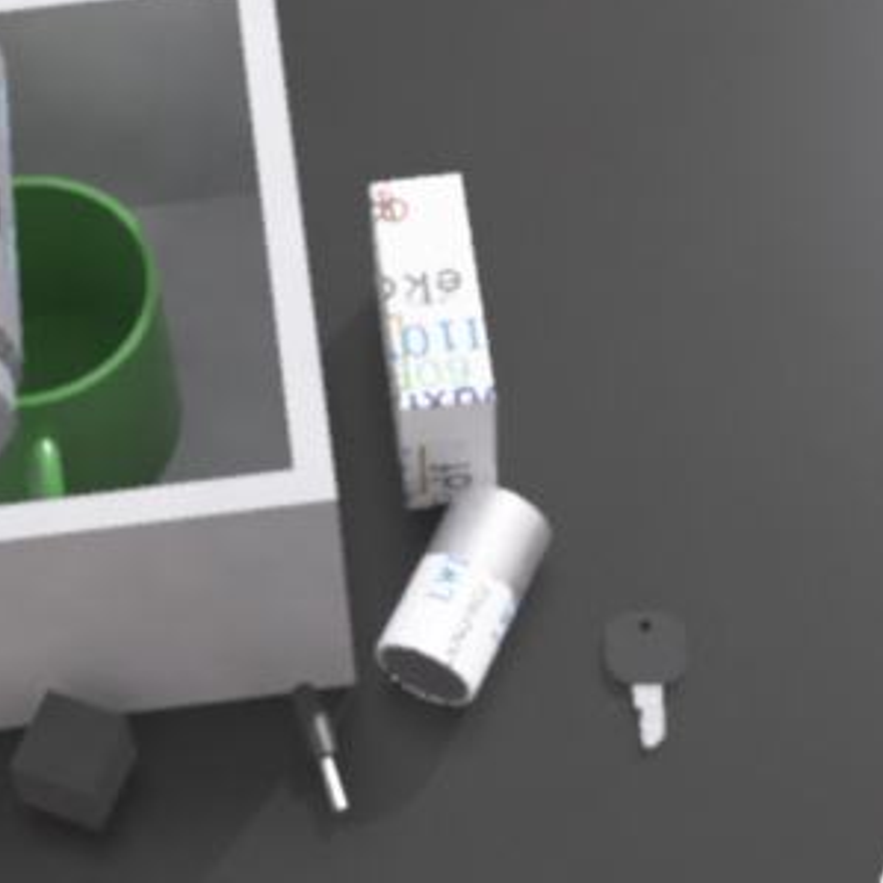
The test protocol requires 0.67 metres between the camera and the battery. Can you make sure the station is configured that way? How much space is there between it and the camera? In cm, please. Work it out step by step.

Physical size ≈ 6.7 cm
Edge pixels: (416, 688), (513, 495)
Size in pixels = √((513 - 416)² + (688 - 495)²) = 216 px
Focal length ≈ 2980 px
Depth = focal length × physical size / size in pixels = 2980 × 6.7 / 216 = 92.4 cm
